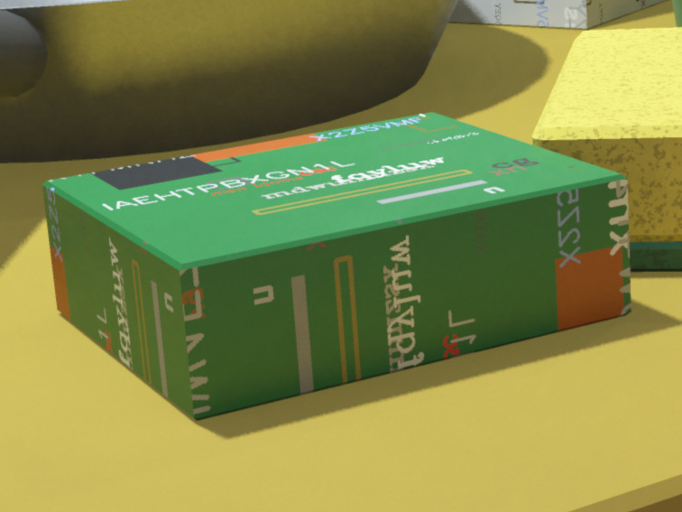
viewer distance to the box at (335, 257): 0.313 metres
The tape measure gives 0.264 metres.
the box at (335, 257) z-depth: 0.264 metres
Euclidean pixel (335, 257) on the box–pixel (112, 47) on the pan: 0.15 metres
